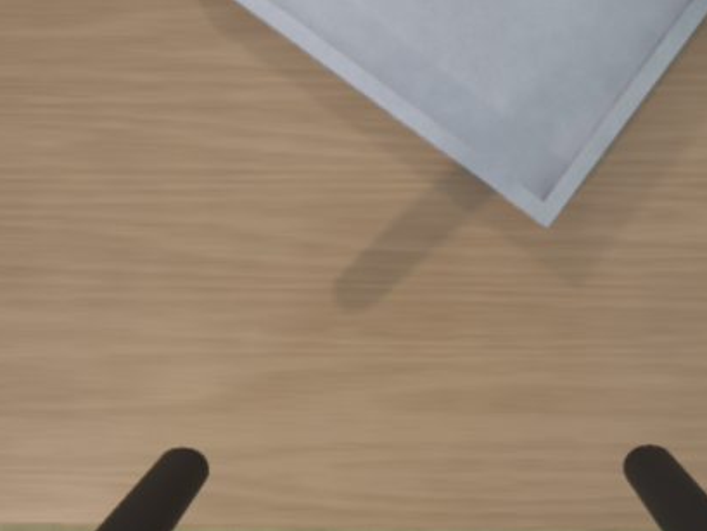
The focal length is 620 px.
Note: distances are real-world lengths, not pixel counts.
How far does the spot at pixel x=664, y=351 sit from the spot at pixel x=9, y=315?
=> Around 184 millimetres.
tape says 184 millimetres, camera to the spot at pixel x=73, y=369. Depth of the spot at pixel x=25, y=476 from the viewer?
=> It's 190 millimetres away.
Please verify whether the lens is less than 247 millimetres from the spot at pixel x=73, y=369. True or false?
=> True
